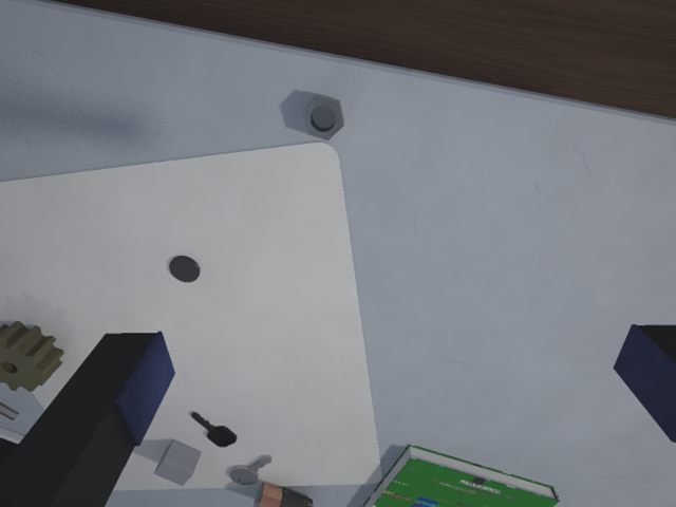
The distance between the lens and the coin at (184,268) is 25.6 centimeters.
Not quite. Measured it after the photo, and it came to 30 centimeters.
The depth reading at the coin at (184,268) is 30 centimeters.
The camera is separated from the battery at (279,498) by 41.8 centimeters.
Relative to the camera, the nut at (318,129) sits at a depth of 24 centimeters.
